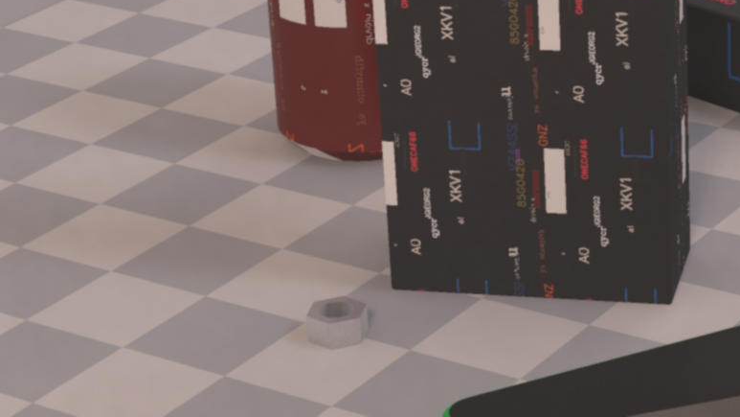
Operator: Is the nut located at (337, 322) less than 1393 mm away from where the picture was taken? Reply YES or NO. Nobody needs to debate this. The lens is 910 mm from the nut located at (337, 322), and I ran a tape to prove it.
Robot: YES.
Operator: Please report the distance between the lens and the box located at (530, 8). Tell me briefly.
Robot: 905 mm.
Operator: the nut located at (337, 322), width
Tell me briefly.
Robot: 22 mm wide.
